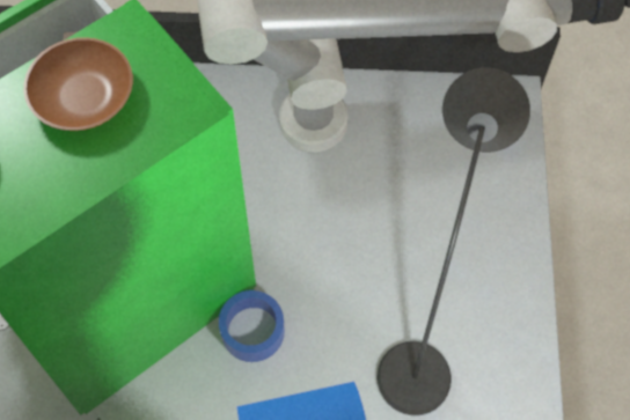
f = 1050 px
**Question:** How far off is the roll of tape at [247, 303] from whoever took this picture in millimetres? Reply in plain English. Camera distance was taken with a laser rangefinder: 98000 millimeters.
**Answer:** Roughly 1636 millimeters. The 98000 millimeters figure must have the wrong number or unit.

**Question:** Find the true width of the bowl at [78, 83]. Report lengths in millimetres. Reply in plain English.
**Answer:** 114 millimeters, roughly.

